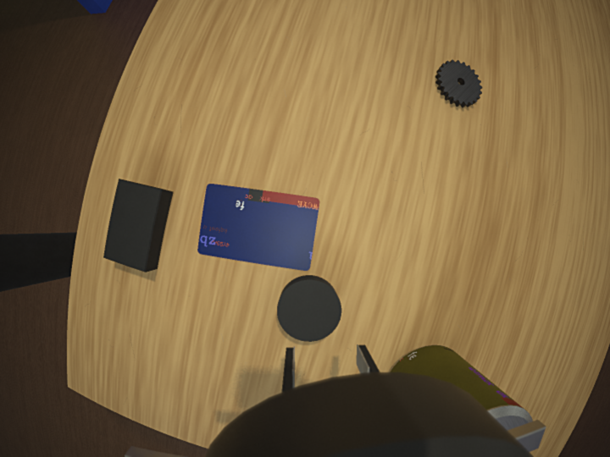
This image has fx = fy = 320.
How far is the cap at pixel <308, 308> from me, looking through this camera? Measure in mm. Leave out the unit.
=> 209
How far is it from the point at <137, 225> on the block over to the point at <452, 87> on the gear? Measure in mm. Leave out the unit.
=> 269
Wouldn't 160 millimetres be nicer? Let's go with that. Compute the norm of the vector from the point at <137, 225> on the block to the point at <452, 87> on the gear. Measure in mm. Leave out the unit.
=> 269
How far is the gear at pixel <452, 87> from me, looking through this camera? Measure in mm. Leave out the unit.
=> 222
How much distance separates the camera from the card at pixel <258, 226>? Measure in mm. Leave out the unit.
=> 229
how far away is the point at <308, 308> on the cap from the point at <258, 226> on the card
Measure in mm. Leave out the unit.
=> 70
